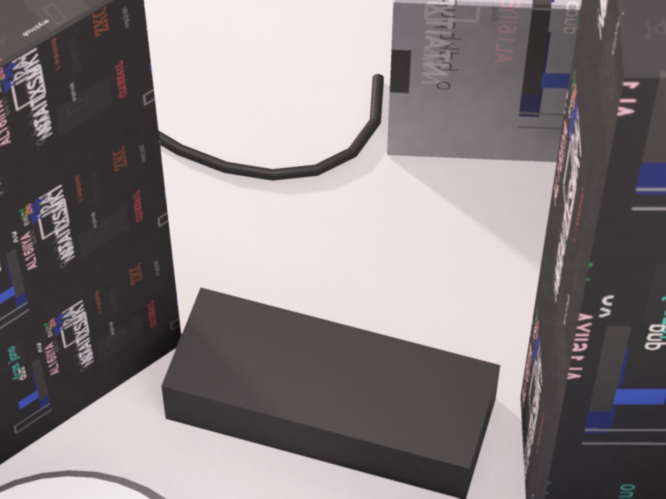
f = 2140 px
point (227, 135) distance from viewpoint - 673 mm
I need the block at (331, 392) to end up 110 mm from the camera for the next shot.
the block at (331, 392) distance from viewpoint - 600 mm
